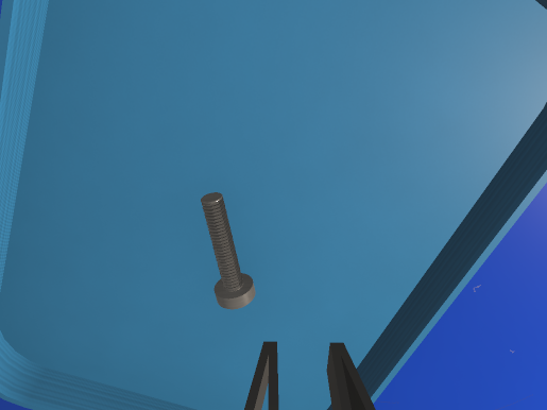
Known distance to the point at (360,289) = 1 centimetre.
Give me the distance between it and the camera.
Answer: About 20.6 centimetres, going by the photo. Is 1 centimetre a typo?
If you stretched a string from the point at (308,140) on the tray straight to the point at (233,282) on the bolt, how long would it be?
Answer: ~7.3 centimetres
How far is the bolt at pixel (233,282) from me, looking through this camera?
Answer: That's 18.5 centimetres.
